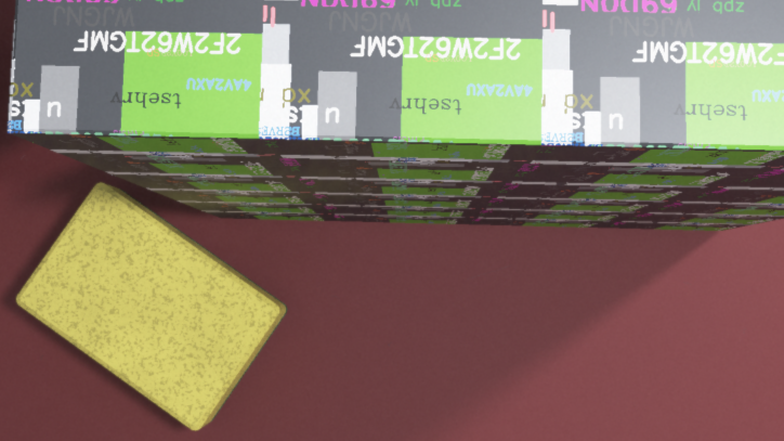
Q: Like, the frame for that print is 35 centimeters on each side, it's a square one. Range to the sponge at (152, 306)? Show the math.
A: Real size ≈ 9.5 cm
Edges: (57, 239), (245, 371)
Size in pixels = √((245 − 57)² + (371 − 239)²) = 230 px
Focal length ≈ 1330 px
Distance from the camera = focal length × real size ÷ size in pixels = 1330 × 9.5 ÷ 230 = 54.9 cm
